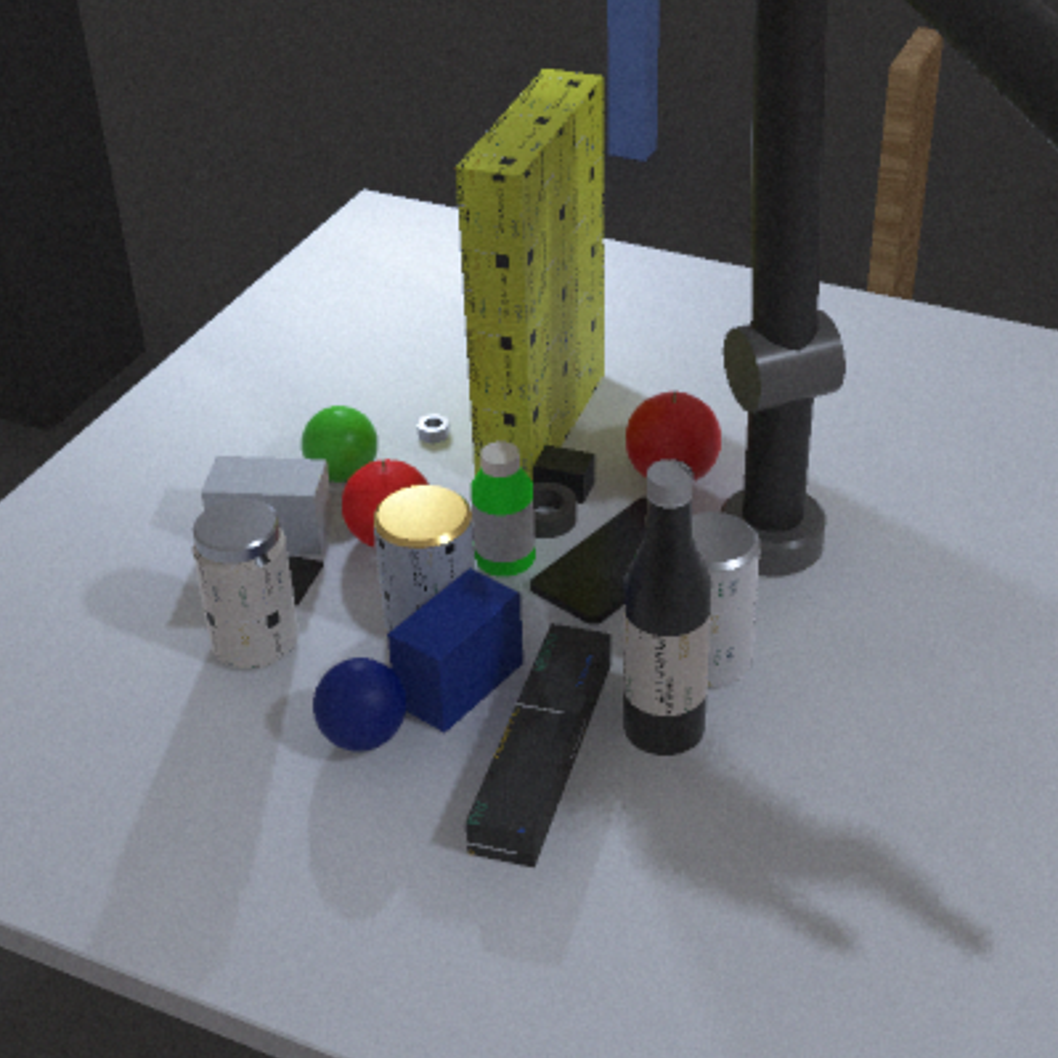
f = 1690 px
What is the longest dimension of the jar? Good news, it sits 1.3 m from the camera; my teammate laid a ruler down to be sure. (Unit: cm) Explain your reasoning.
Depth ~ 130.0 cm (as stated)
Edge pixels: (232, 499), (257, 667)
Span in the image = sqrt((257 - 232)**2 + (667 - 499)**2) = 170 px
True span = depth * span in the image / focal length = 130.0 * 170 / 1690 = 13.1 cm
